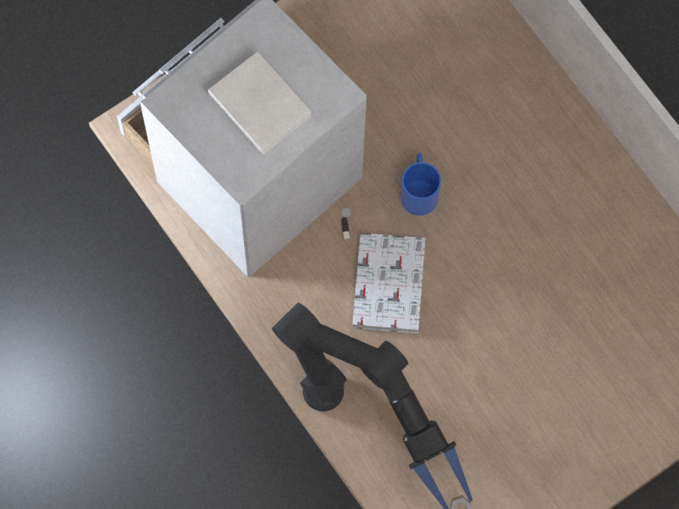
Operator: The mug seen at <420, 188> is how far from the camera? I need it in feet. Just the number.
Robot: 16
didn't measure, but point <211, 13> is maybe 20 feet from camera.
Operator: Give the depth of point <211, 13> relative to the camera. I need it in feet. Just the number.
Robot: 18.6
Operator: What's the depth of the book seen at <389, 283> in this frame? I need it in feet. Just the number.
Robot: 15.8
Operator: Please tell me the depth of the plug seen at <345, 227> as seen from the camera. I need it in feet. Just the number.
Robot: 15.9
